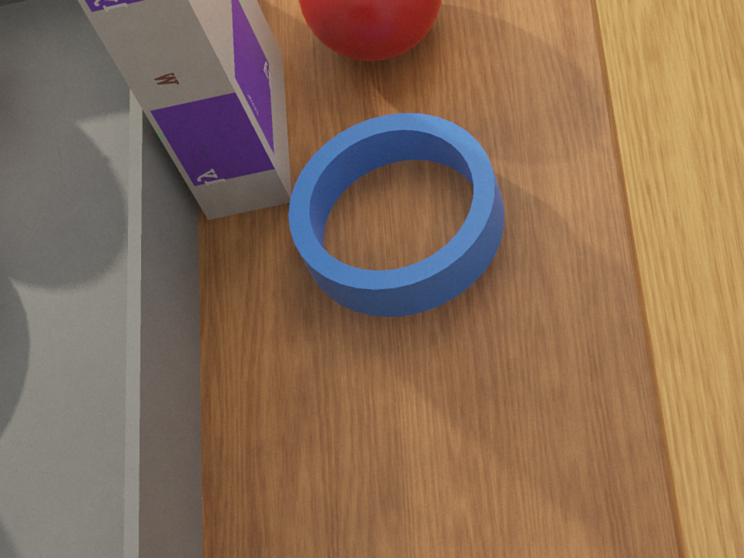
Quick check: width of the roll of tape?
About 0.093 meters
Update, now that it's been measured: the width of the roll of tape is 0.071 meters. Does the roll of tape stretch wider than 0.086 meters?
No
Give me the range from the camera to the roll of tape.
About 0.625 meters
